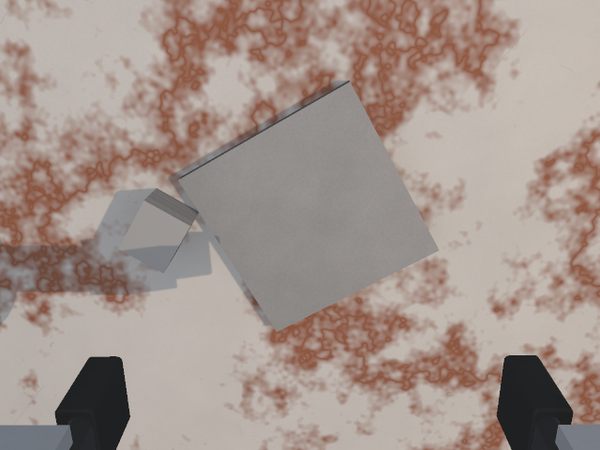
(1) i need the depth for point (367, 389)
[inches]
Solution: 10.5
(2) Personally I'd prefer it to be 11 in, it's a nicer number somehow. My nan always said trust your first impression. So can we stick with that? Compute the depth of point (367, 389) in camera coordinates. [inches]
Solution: 10.5
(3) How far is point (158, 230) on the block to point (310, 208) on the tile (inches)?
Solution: 2.4
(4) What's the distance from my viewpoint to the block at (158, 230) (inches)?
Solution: 8.8
